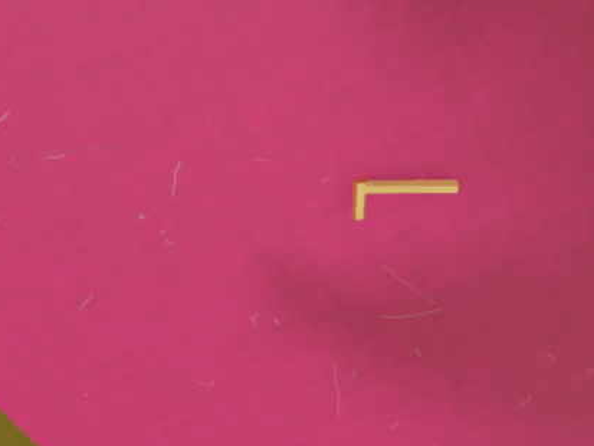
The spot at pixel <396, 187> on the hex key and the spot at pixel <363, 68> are 40 mm apart.
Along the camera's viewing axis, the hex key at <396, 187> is 202 mm out.
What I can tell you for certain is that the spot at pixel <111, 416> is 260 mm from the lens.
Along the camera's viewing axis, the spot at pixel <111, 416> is 260 mm out.
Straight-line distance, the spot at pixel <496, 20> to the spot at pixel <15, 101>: 144 mm.
